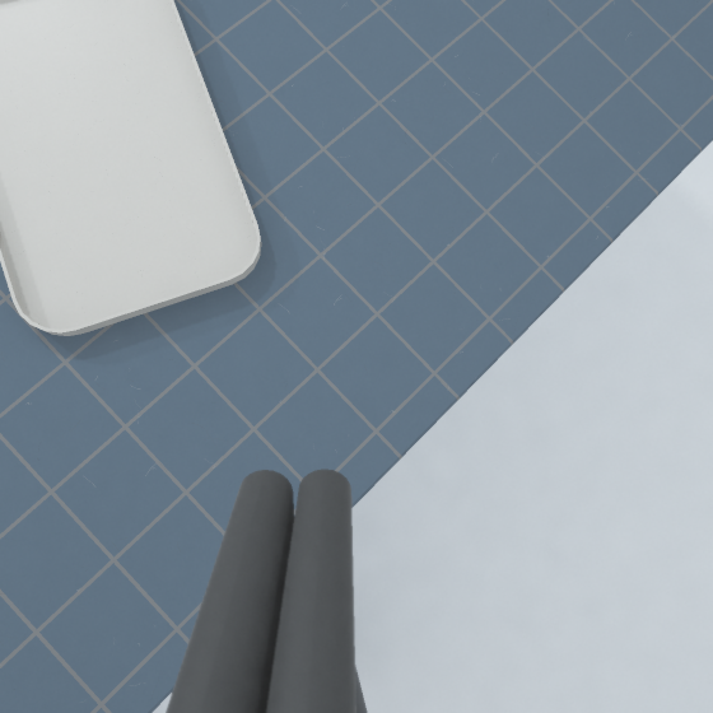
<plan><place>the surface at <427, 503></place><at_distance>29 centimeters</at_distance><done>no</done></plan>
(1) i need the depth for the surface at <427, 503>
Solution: The depth of the surface at <427, 503> is 117.6 centimeters.
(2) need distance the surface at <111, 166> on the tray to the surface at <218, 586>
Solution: Straight-line distance, the surface at <111, 166> on the tray to the surface at <218, 586>: 33.4 centimeters.
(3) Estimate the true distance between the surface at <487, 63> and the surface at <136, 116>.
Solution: From the surface at <487, 63> to the surface at <136, 116> it is 25.1 centimeters.
